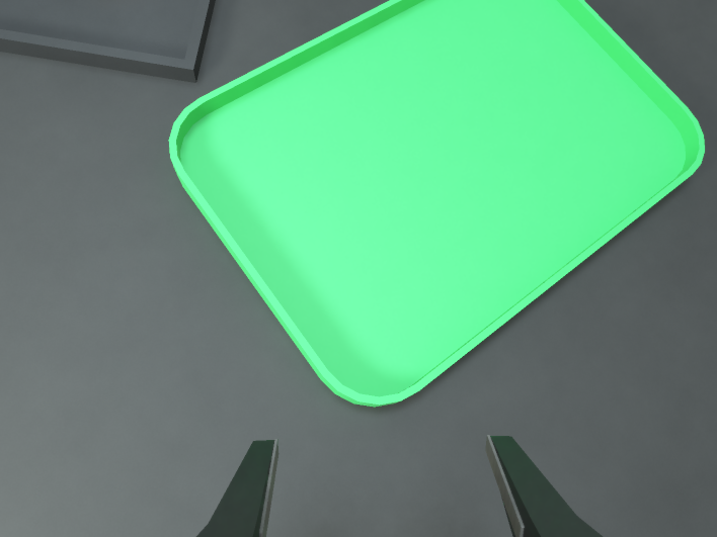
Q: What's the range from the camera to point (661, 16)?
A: 407 millimeters
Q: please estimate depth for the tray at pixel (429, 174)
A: 336 millimeters
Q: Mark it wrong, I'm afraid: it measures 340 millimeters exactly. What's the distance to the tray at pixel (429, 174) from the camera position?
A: 340 millimeters
